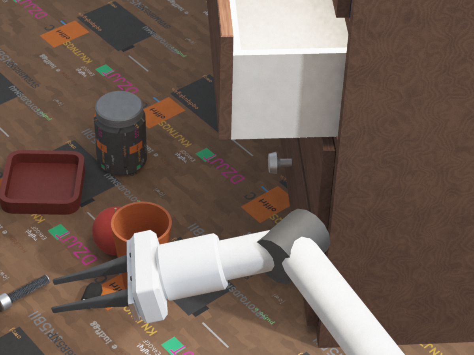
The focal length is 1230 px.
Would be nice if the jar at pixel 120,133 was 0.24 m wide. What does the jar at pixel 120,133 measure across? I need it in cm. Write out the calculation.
Distance ≈ 158.3 cm
Opposite edges: (94, 133), (145, 132)
Apparent span = √((145 − 94)² + (133 − 132)²) = 51 px
Real span = distance × apparent span ÷ focal length = 158.3 × 51 ÷ 1230 = 6.6 cm
